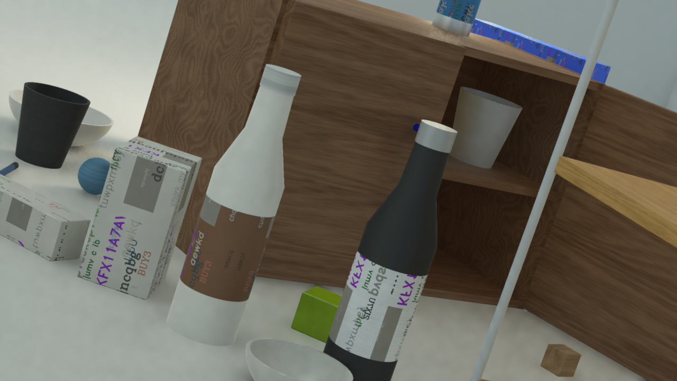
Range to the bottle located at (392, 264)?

108.3cm

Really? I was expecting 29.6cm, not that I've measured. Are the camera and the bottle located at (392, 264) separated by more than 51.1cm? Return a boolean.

true

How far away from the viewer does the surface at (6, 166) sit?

147.1cm

